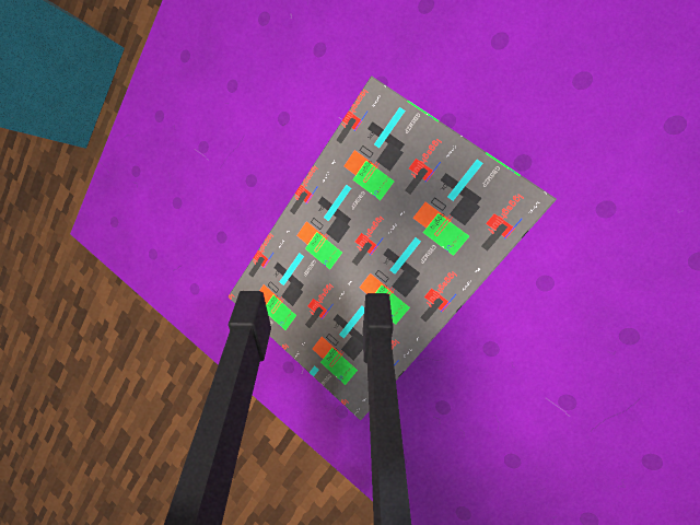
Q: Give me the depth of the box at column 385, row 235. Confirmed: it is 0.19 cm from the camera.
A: It looks closer to 0.191 meters, so I'd double-check that 0.19 cm.
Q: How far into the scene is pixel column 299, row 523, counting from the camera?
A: 1.023 meters.
